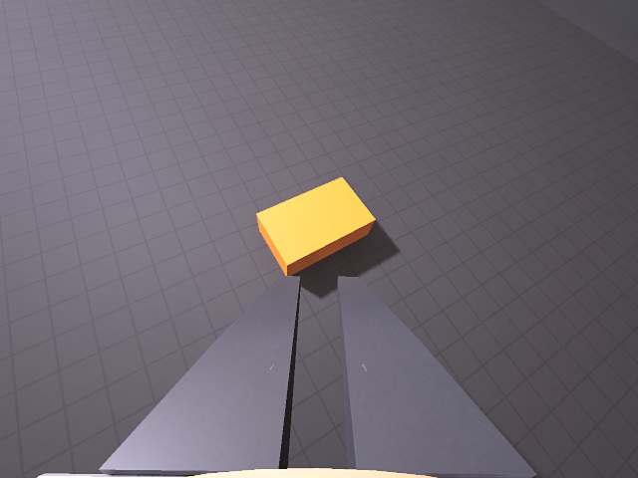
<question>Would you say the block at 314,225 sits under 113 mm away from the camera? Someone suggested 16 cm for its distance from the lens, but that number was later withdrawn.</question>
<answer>no</answer>
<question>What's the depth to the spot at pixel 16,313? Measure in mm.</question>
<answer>119 mm</answer>
